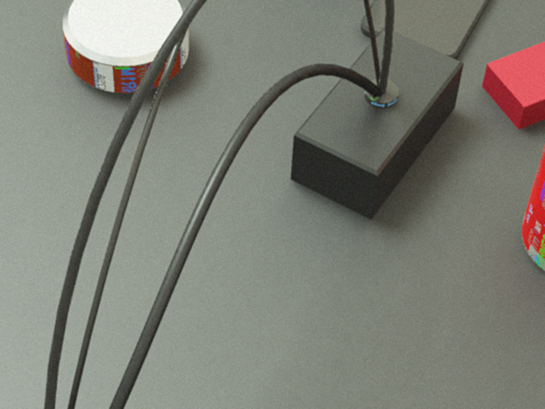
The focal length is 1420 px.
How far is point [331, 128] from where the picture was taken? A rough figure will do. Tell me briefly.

Roughly 0.89 m from the viewpoint.

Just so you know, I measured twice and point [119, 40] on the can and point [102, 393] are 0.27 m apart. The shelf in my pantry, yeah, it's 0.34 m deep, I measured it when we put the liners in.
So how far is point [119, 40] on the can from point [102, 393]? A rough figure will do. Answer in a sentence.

It's 0.27 m, as stated.

